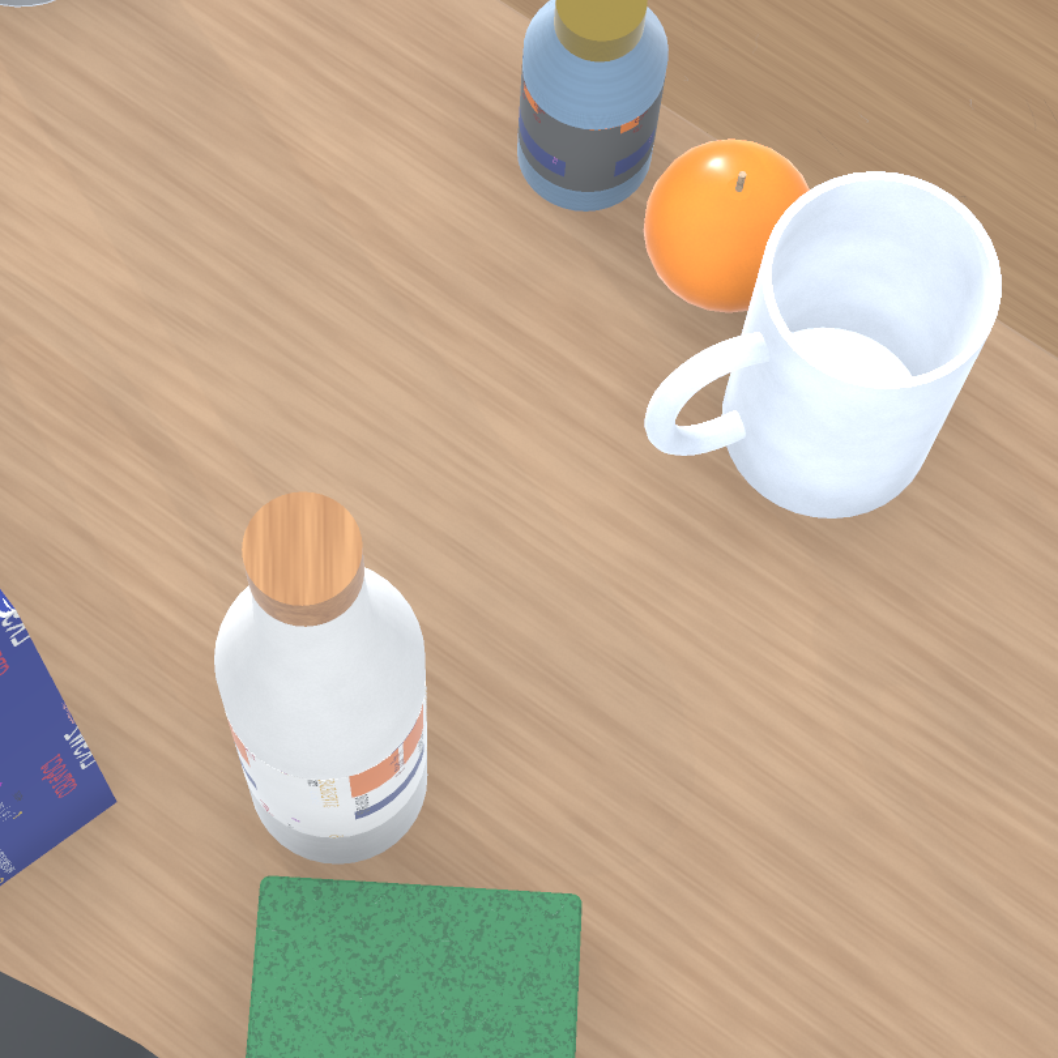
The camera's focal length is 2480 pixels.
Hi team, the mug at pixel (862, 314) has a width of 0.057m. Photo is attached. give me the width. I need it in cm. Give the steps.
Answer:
Real span = 5.7 cm, as given
No estimate is needed, so the answer is 5.7 cm.
